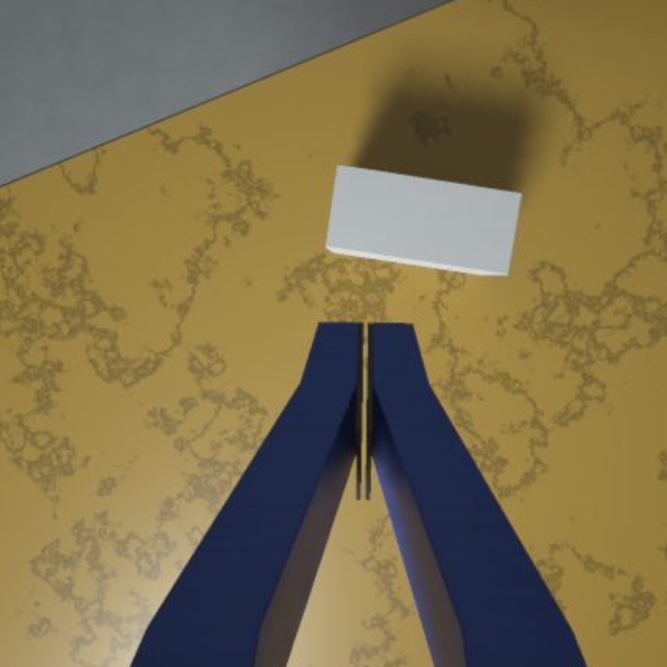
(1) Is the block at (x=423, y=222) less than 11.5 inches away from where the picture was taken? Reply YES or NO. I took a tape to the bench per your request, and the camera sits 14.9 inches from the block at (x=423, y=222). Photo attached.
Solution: NO
